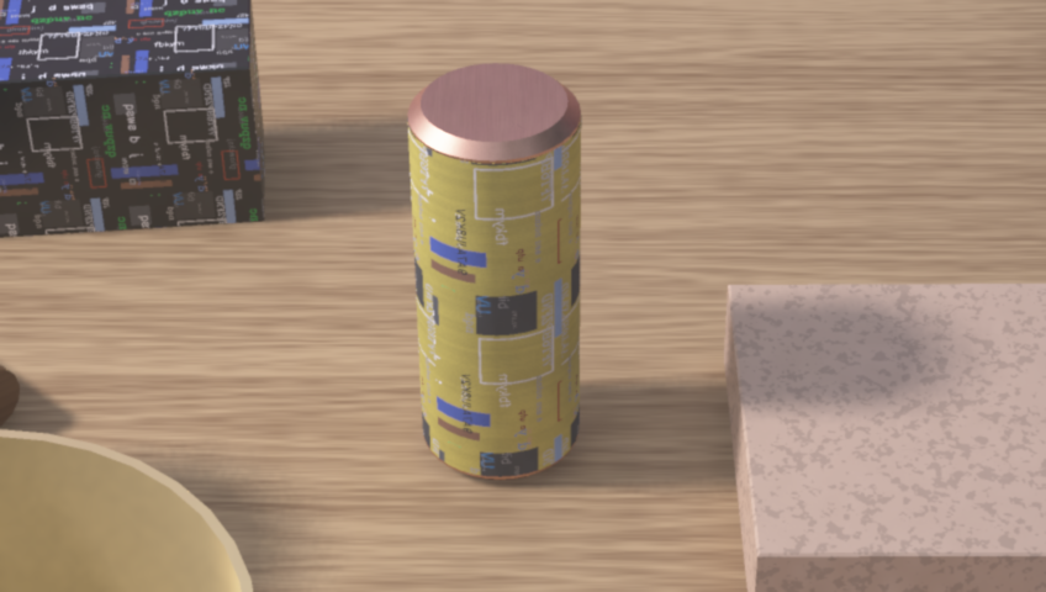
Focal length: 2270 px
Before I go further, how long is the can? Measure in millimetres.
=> Maybe 139 mm.
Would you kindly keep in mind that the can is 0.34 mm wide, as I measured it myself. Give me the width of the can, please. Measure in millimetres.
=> It looks closer to 52 mm, so I'd double-check that 0.34 mm.
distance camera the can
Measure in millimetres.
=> That's 696 mm.
